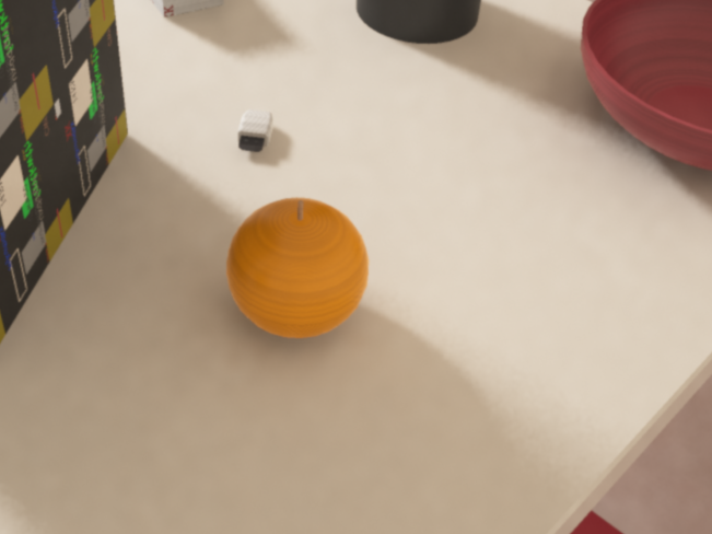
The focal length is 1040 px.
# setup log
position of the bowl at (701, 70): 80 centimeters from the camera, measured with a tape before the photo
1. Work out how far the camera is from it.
80 centimeters
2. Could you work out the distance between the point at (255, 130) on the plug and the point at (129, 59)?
13.7 centimeters
